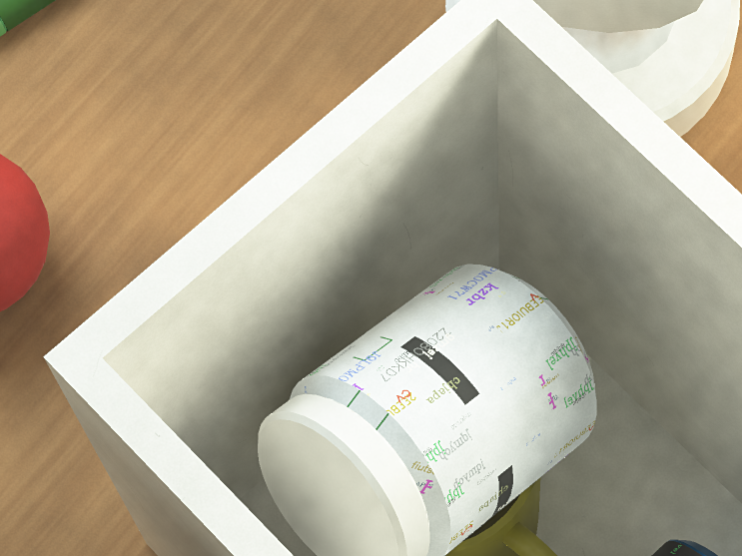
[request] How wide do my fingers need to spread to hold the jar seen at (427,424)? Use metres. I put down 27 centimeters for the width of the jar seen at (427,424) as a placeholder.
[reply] 0.076 m
